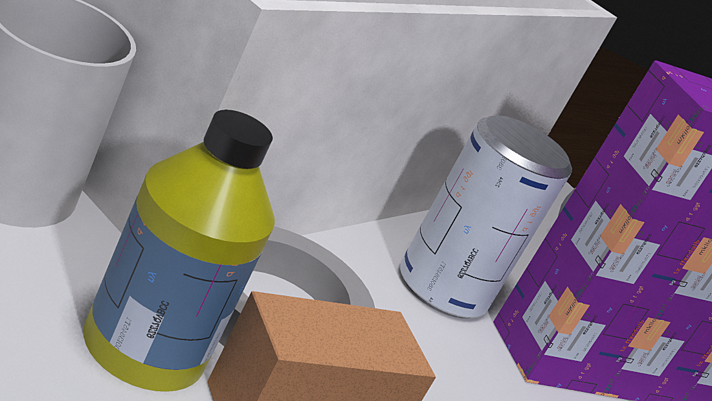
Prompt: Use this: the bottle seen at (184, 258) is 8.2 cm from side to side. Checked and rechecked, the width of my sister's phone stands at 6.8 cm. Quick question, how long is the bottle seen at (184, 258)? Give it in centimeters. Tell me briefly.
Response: 18.6 cm.

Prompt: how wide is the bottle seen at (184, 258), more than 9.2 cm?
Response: No.

